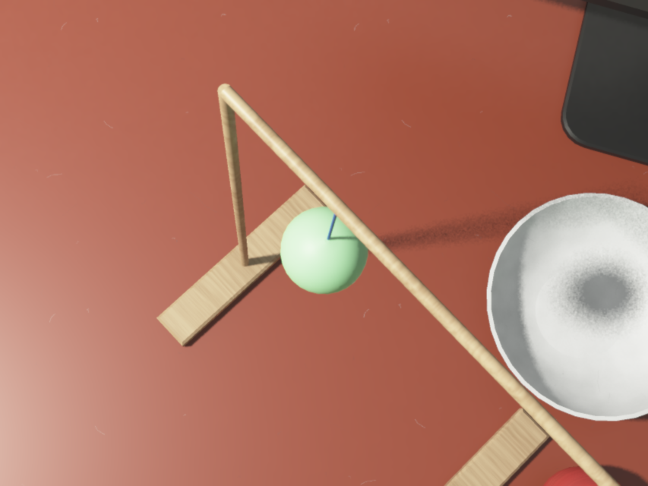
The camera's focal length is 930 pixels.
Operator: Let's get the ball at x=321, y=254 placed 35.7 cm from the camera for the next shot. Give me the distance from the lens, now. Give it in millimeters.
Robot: Approx. 433 millimeters.
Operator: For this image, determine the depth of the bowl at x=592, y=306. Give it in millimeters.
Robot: Approx. 755 millimeters.
